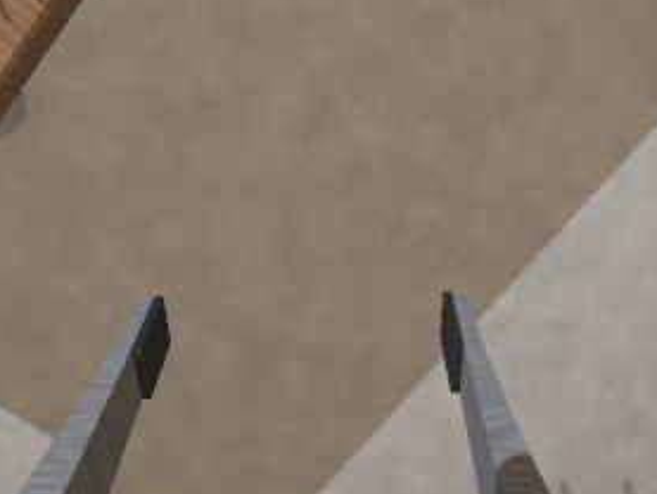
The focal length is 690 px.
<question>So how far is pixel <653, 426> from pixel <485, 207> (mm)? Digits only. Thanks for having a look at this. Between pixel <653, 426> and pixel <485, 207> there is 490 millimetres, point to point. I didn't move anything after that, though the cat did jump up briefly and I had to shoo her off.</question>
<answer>490</answer>
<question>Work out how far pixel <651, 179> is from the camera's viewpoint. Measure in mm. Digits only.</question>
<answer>977</answer>
